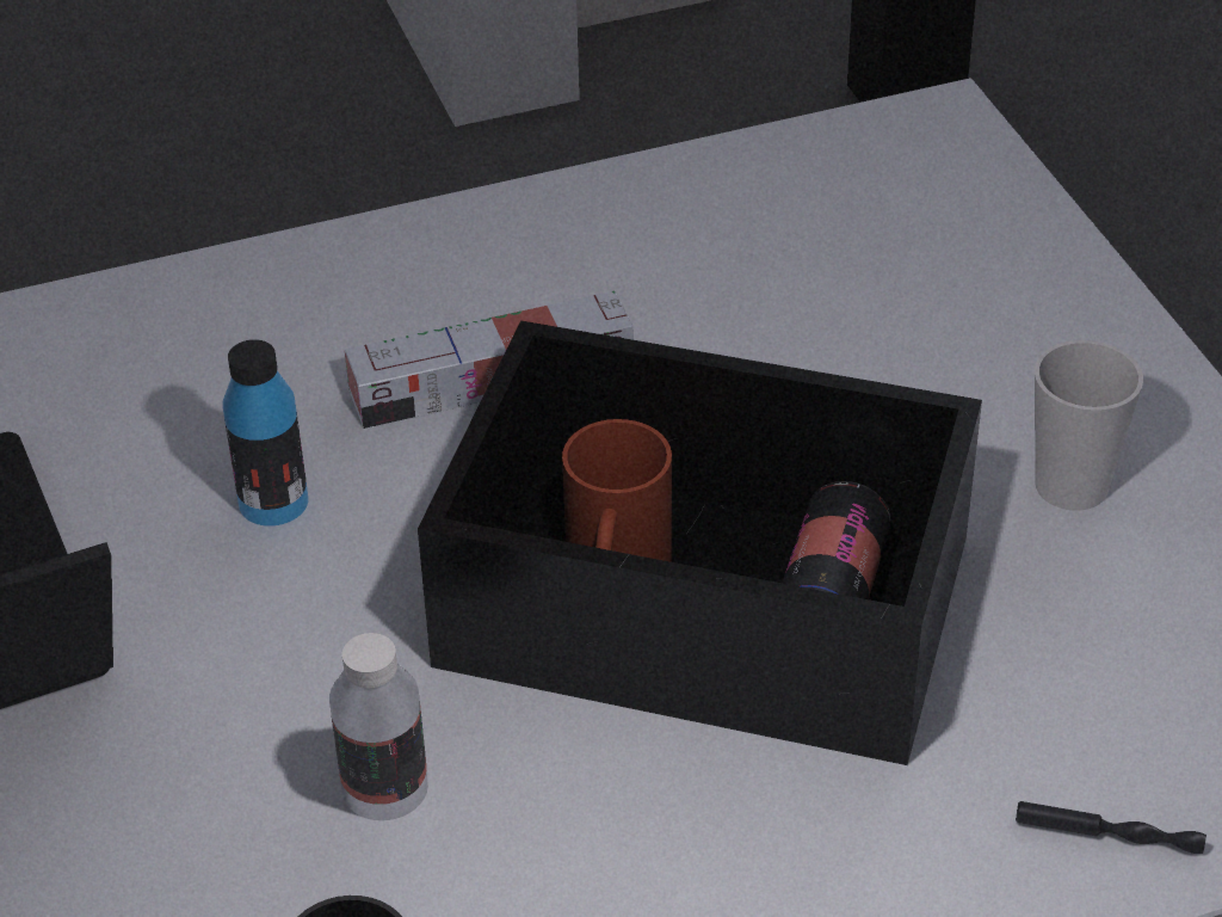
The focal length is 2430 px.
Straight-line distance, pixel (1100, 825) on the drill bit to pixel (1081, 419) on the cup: 0.28 metres.
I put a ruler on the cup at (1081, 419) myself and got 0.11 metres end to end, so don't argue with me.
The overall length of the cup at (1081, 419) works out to 0.11 metres.
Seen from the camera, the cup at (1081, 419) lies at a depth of 1.53 metres.
